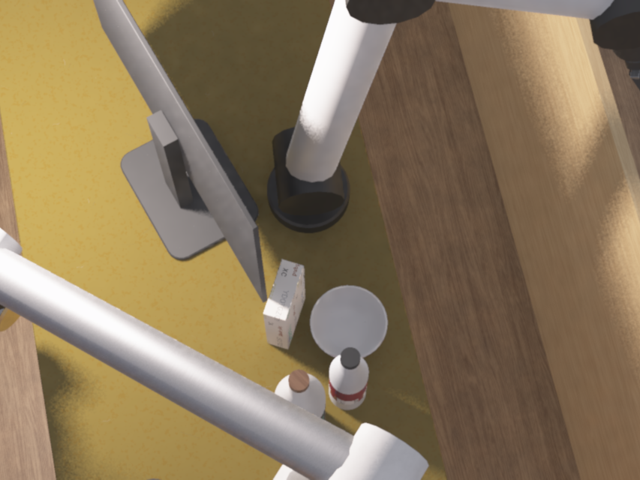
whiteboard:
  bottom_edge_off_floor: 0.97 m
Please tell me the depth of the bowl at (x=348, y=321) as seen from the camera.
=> The depth is 2.24 m.
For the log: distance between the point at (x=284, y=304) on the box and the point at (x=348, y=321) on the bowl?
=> They're about 0.2 m apart.
